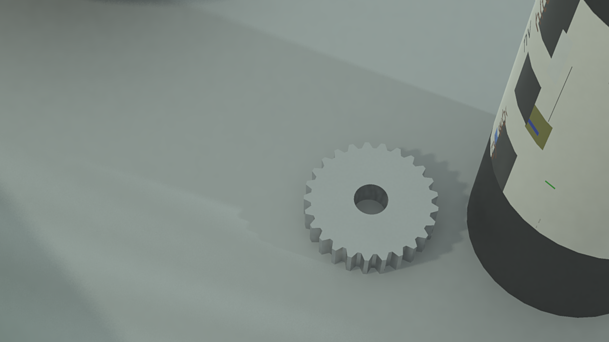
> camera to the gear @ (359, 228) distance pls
roughly 0.257 m
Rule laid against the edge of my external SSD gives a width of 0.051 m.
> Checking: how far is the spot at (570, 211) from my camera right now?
roughly 0.208 m
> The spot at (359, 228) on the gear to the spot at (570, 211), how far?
roughly 0.068 m
